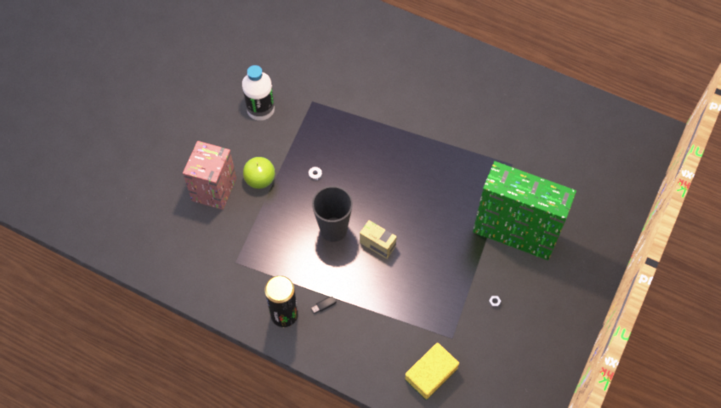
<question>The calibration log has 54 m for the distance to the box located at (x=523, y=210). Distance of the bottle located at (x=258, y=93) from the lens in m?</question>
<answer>1.94 m or so.</answer>
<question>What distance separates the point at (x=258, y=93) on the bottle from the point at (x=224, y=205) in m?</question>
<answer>roughly 0.24 m</answer>
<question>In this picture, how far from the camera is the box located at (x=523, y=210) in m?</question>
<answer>That 54 m doesn't fit this picture. I'd estimate 1.75 m.</answer>
